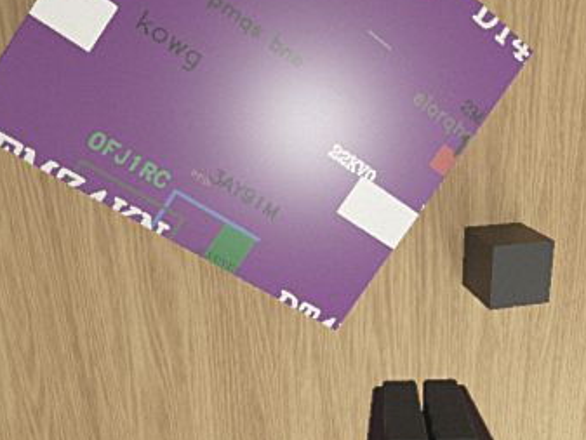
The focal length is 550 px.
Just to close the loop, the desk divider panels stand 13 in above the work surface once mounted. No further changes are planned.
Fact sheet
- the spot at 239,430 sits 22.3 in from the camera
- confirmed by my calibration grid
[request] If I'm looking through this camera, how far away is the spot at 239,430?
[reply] 22.3 in
